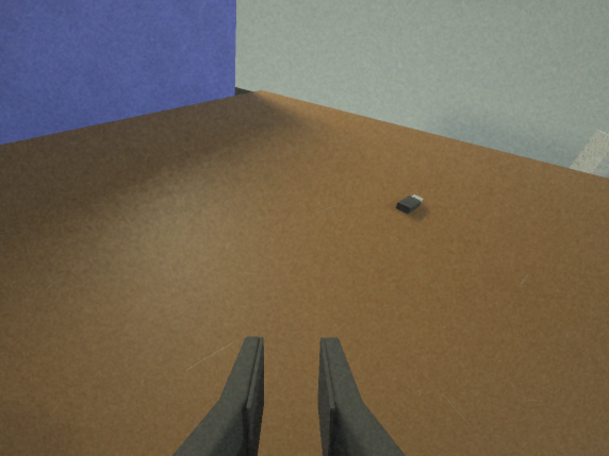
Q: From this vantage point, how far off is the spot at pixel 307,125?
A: 550 mm
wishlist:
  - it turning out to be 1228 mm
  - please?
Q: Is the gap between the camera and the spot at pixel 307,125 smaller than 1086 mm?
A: yes
